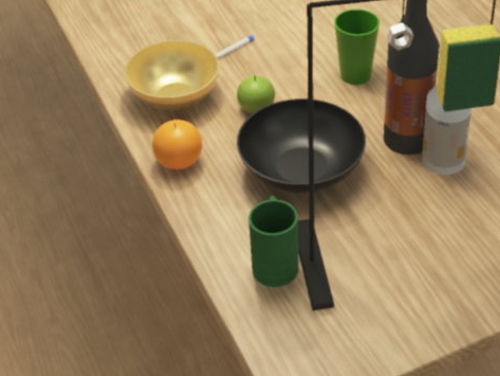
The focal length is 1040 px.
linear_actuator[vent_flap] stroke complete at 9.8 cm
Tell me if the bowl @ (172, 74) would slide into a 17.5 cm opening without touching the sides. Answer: Yes
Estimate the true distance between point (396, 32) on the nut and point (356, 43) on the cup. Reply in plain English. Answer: roughly 49.1 cm
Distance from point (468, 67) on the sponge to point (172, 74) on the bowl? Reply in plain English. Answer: Around 68.3 cm.
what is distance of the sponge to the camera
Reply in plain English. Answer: It's roughly 122.2 cm from the lens.
